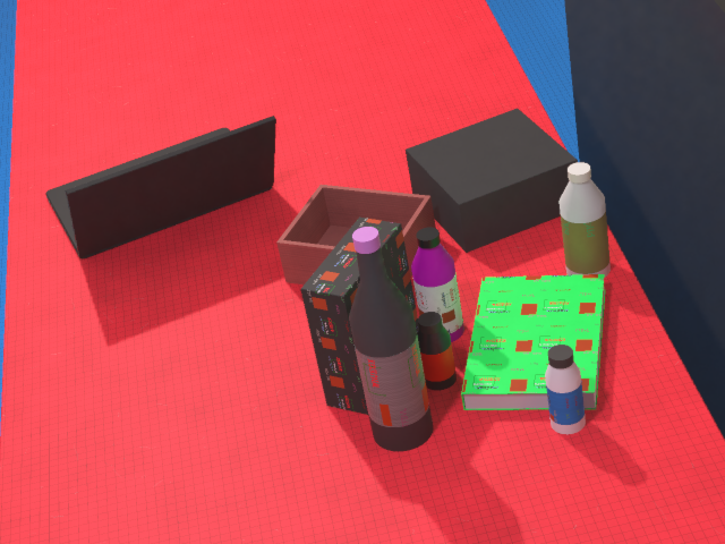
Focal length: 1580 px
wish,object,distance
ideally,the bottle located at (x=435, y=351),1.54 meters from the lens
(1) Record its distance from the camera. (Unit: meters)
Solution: 1.98
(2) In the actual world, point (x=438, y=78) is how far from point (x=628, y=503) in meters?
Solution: 1.07
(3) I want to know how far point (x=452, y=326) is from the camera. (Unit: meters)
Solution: 2.08
